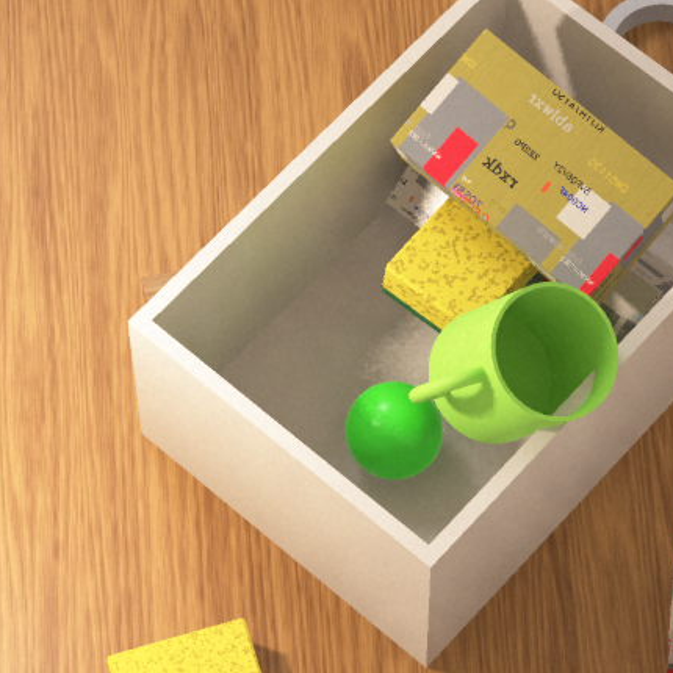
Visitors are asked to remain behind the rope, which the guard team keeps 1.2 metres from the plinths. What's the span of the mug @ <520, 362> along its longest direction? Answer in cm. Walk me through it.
Depth: about 231.2 cm
Edges: (435, 402), (611, 327)
Size in the image = sqrt((611 - 435)^2 + (402 - 327)^2) = 191 px
Focal length: about 3580 px
True size = depth * size in the image / focal length = 231.2 * 191 / 3580 = 12.3 cm
